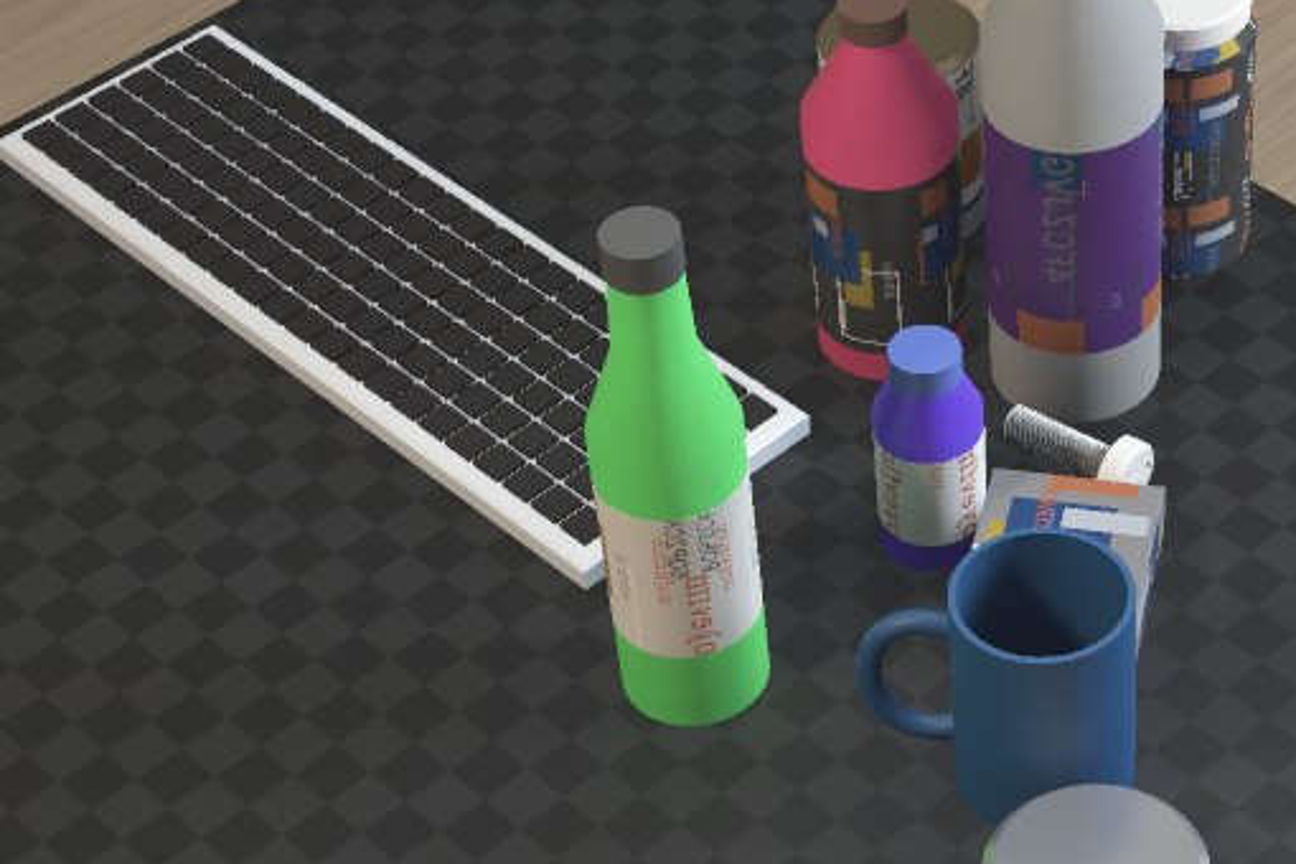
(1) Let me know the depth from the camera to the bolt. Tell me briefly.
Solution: Its depth is about 1.368 m.
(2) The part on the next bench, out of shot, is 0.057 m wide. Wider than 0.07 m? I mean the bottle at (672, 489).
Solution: No.
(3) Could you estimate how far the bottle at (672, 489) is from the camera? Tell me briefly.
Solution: Somewhere near 1.196 m.
